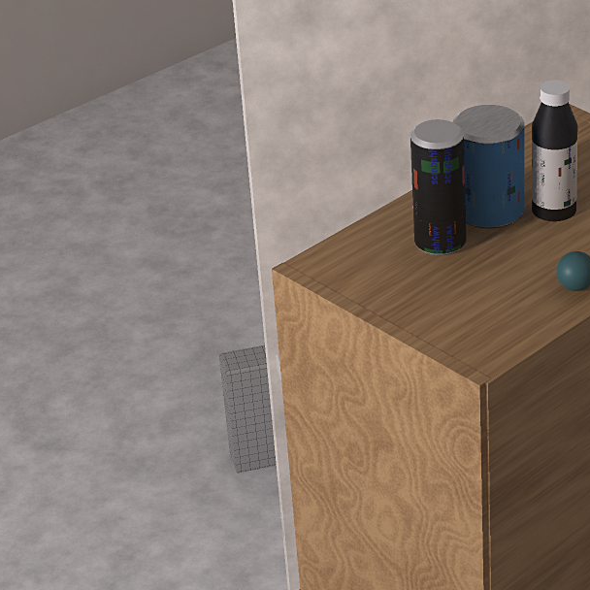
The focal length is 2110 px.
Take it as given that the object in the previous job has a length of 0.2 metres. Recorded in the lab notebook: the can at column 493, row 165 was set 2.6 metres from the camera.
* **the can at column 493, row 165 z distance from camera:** 2.6 metres
